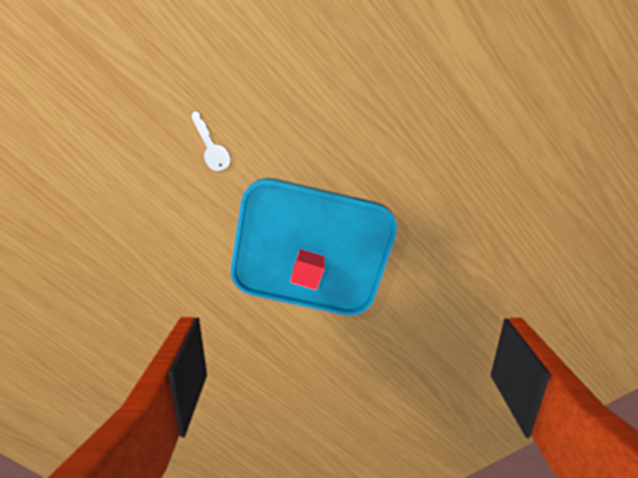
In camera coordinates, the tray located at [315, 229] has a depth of 39.9 centimeters.
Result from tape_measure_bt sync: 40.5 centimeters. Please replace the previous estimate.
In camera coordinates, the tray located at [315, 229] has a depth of 40.5 centimeters.
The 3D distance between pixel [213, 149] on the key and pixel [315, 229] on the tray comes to 13 centimeters.
